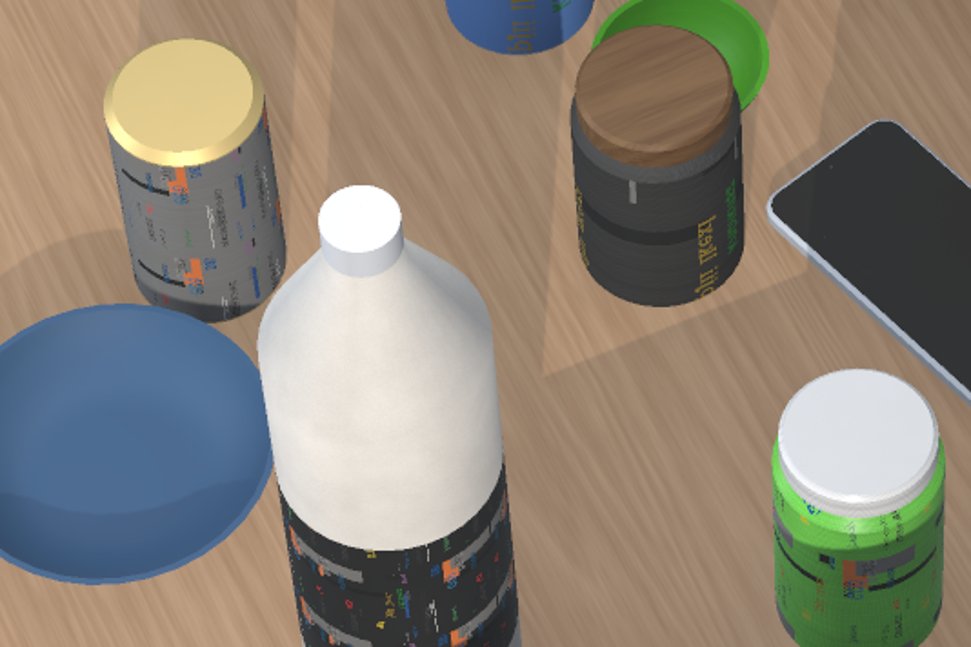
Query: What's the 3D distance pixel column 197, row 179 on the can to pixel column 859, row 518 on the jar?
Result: around 0.32 m
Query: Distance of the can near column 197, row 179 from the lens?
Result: around 2.32 m
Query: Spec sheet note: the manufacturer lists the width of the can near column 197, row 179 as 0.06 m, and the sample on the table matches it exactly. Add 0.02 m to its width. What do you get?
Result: 0.08 m
